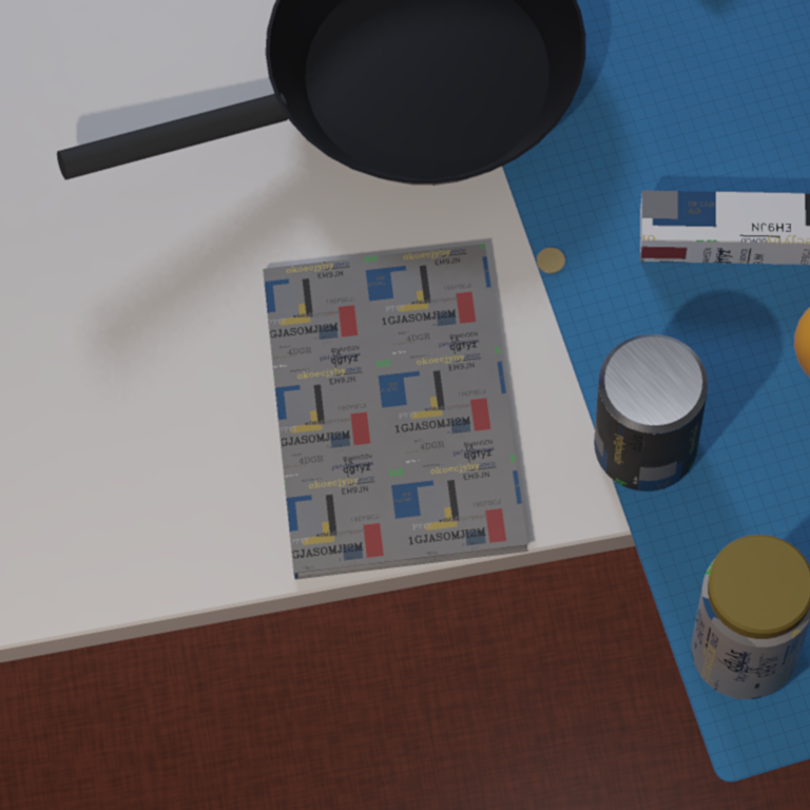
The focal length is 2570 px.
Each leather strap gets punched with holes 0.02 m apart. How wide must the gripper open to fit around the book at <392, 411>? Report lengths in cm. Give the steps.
Depth ≈ 183.5 cm
Edges: (279, 424), (506, 397)
Size in pixels = √((506 - 279)² + (424 - 397)²) = 229 px
True size = depth · size in pixels / focal length = 183.5 · 229 / 2570 = 16.4 cm
